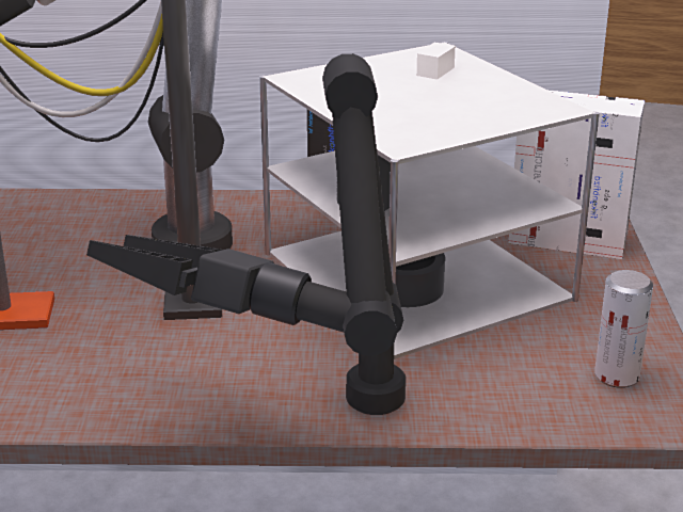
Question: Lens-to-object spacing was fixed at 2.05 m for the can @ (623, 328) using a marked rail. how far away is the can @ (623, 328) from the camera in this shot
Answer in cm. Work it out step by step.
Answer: Distance = 205.0 cm (your figure)
So the depth is 205.0 cm.
